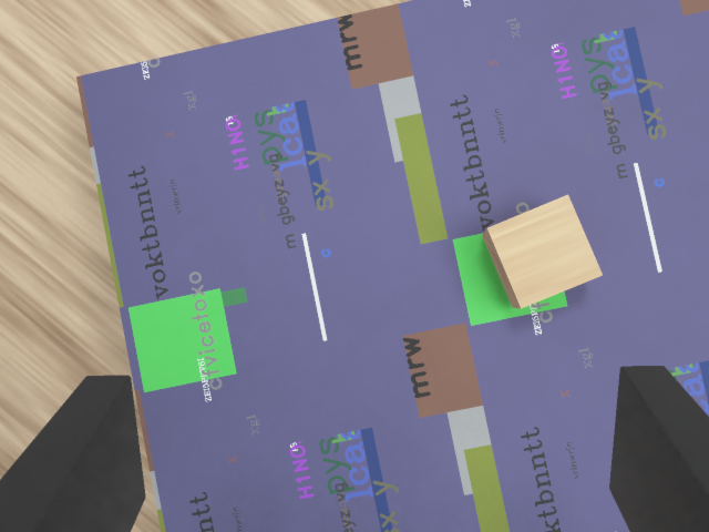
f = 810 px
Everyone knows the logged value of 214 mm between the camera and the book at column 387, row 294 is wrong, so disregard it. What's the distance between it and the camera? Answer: 242 mm
